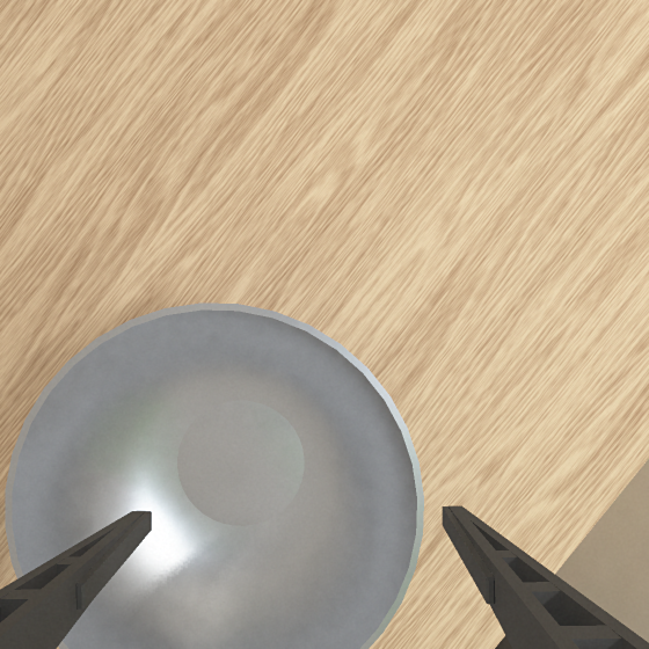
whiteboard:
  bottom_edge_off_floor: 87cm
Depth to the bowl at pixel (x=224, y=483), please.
24.1cm
